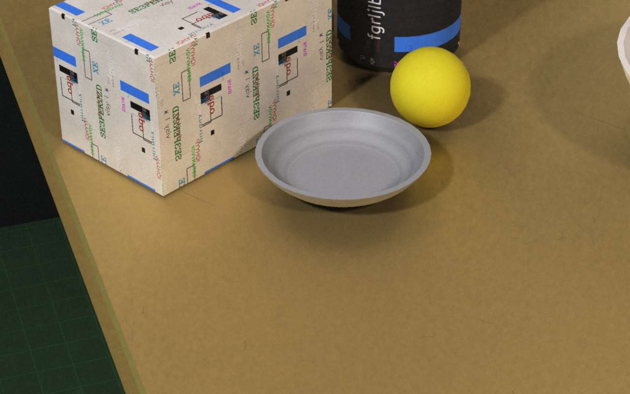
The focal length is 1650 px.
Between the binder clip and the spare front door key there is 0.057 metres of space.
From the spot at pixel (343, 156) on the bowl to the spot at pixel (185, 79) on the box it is 0.09 metres.
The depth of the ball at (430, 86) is 0.798 metres.
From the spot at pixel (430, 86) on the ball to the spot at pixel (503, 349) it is 0.17 metres.
